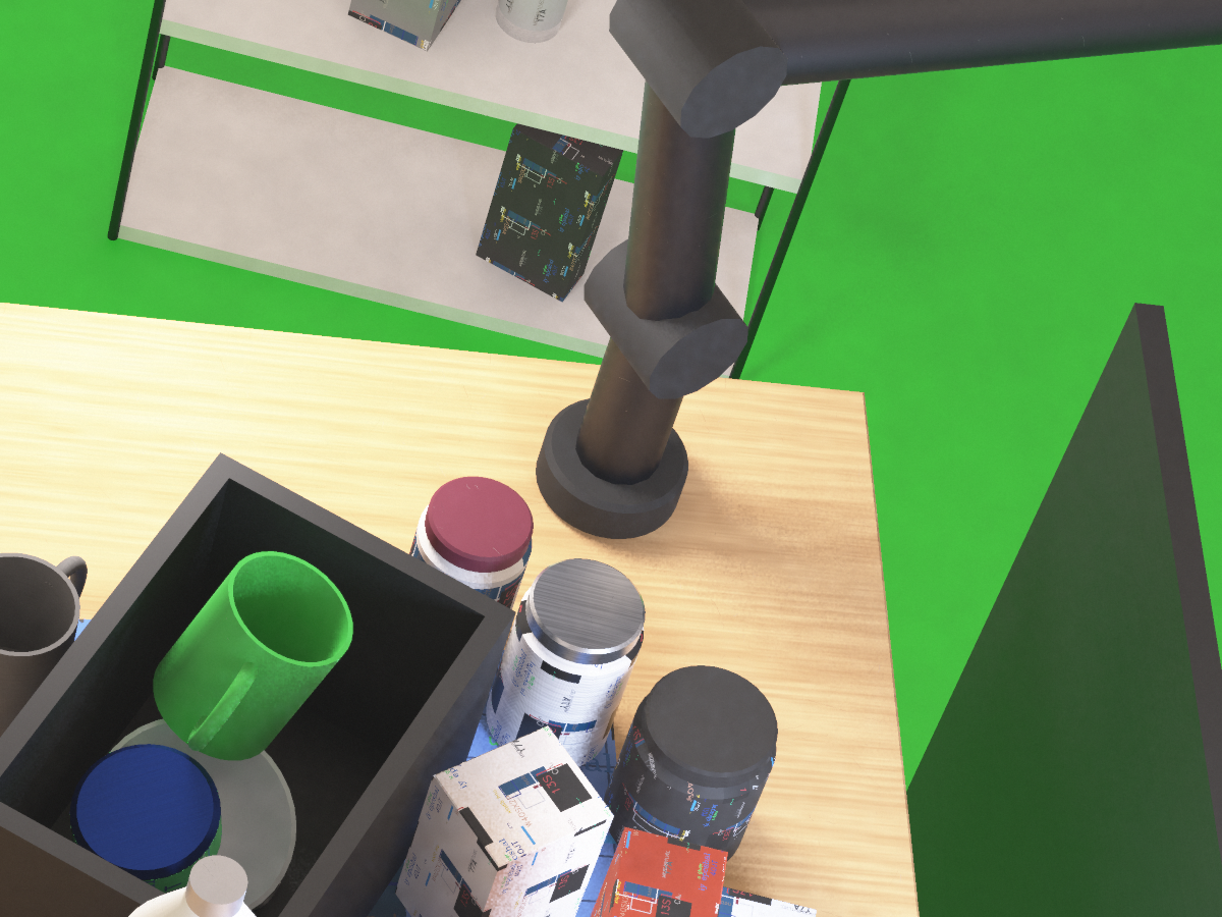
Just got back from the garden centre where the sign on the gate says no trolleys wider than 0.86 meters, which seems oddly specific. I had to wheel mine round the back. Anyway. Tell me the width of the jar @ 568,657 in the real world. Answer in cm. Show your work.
Depth ≈ 277.1 cm
Edge pixels: (508, 639), (627, 679)
Apparent size = √((627 - 508)² + (679 - 639)²) = 126 px
Focal length ≈ 4610 px
True size = depth · apparent size / focal length = 277.1 · 126 / 4610 = 7.6 cm
